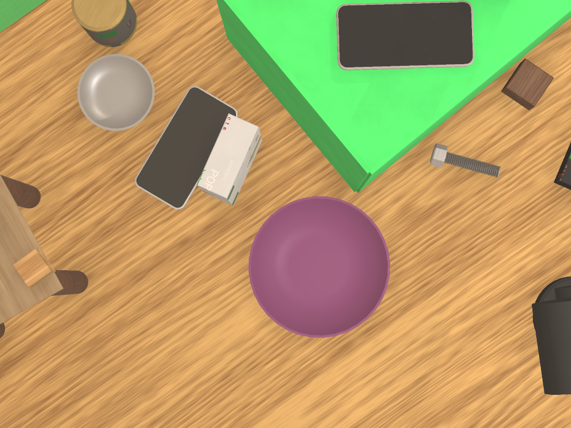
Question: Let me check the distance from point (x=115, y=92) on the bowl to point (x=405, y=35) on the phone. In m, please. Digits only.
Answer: 0.5

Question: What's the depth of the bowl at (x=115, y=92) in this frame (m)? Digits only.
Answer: 1.8

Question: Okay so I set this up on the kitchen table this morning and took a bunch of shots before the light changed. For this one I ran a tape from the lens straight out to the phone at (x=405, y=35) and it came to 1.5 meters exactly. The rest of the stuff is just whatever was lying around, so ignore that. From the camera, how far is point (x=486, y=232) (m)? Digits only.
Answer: 1.8

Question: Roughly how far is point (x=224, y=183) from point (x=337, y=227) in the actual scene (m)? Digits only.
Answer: 0.2

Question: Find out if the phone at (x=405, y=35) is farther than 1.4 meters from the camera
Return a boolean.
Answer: true

